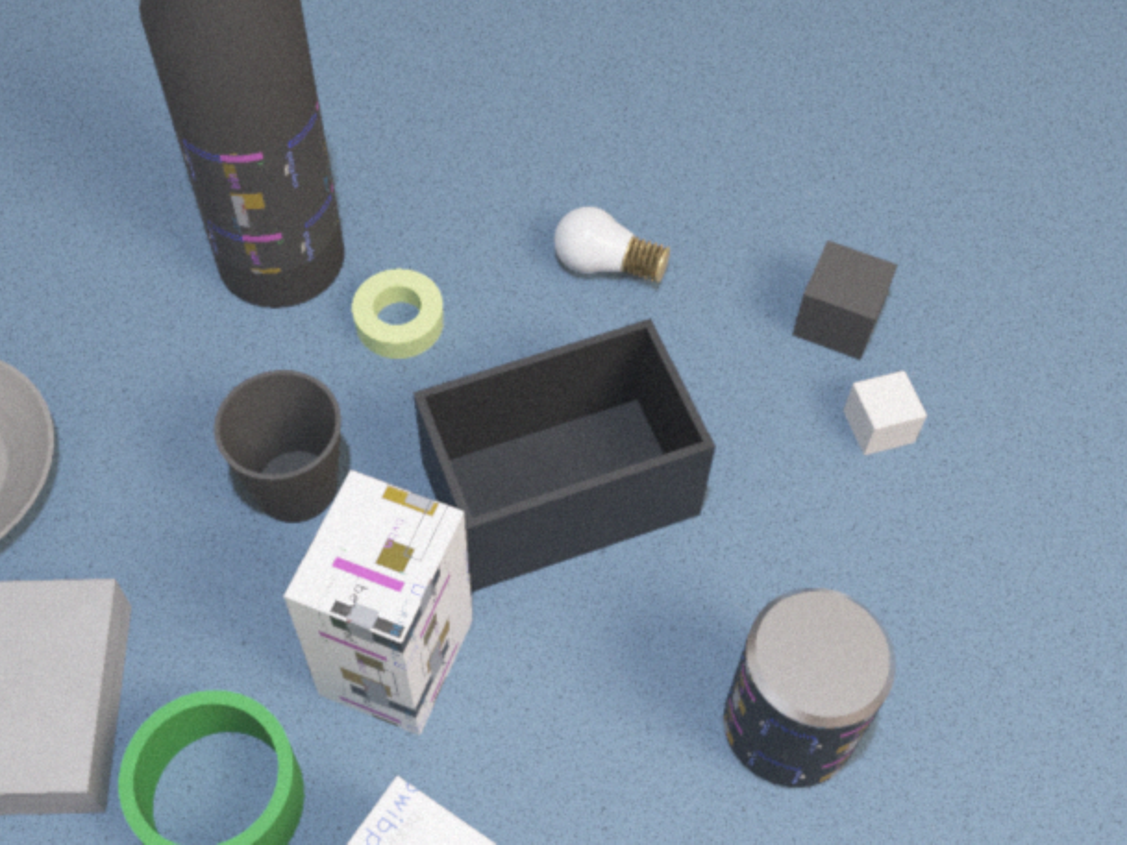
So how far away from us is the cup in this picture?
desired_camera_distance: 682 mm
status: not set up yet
896 mm.
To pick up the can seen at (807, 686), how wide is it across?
70 mm.
